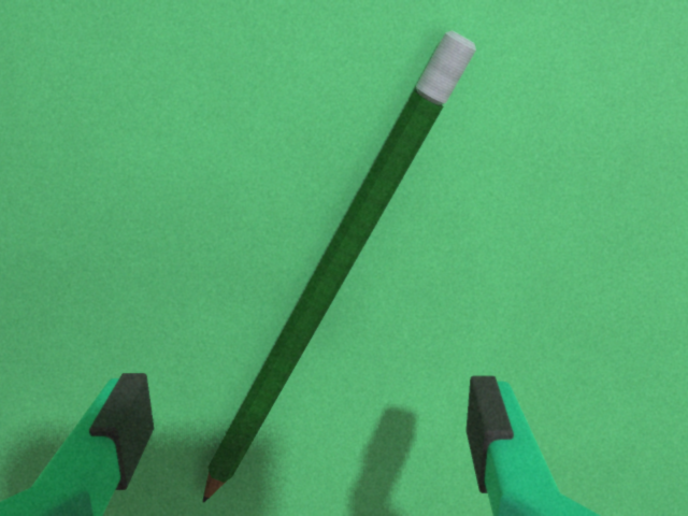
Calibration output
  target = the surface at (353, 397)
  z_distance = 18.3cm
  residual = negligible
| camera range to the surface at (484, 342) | 17.5cm |
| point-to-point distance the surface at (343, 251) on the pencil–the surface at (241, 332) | 3.8cm |
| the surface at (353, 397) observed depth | 18.3cm |
